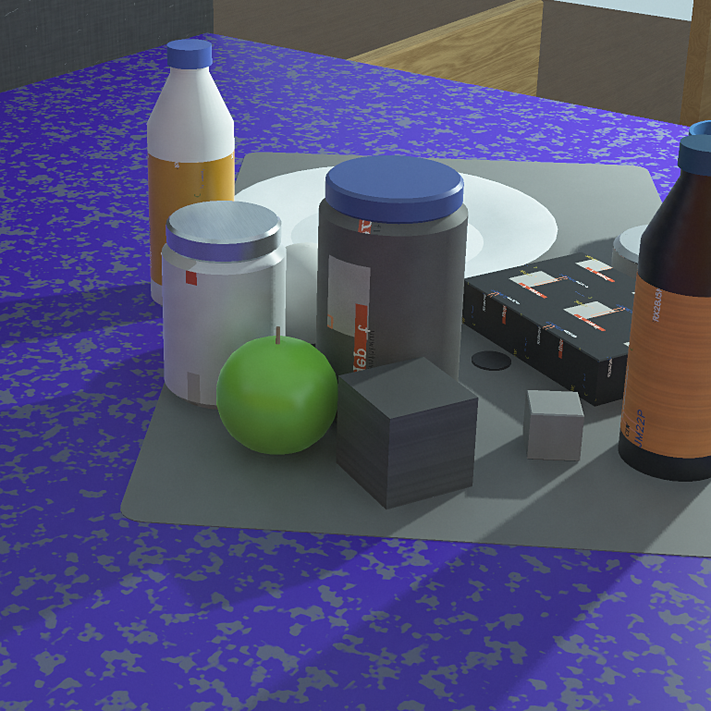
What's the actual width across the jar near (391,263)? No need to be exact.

3 inches.

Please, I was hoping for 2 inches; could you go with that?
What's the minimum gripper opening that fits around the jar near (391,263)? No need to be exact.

3 inches.

